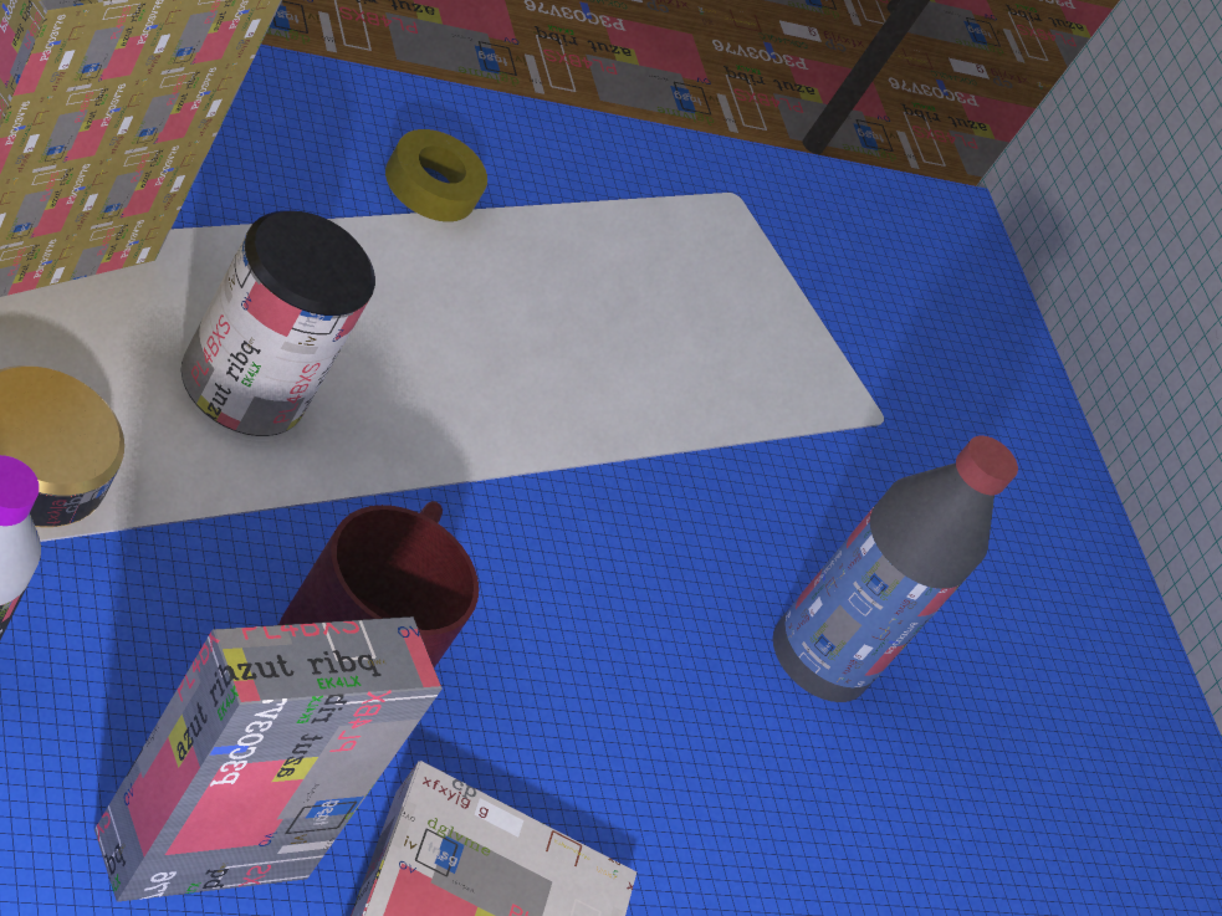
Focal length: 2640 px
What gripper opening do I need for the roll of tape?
About 6 centimeters across.
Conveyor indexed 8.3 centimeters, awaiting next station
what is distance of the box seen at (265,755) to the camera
I'd say 115.6 centimeters.
